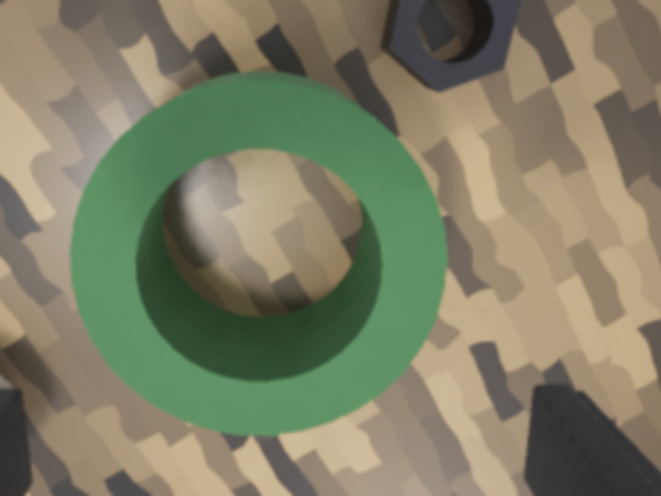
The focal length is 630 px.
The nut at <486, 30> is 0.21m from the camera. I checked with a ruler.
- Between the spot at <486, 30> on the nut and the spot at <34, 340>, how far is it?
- I get 0.208m.
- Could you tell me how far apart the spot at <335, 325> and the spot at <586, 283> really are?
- Straight line: 0.107m.
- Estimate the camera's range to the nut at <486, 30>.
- The depth is 0.21m.
